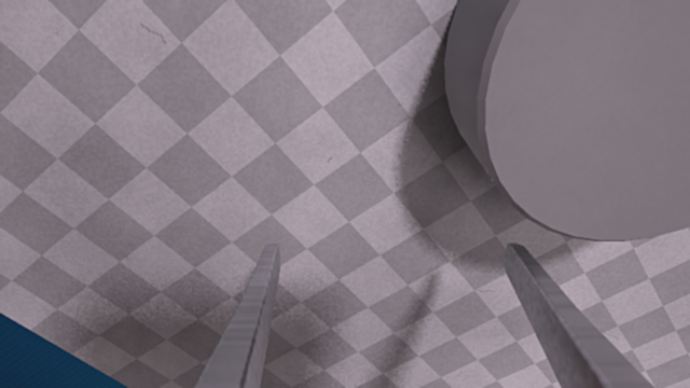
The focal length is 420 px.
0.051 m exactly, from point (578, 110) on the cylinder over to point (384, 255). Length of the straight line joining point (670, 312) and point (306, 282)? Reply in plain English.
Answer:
Straight line: 0.092 m.
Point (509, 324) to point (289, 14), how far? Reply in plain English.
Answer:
It comes to 0.09 m.
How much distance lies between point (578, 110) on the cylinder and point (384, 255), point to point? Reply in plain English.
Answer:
It's 0.051 m, as stated.
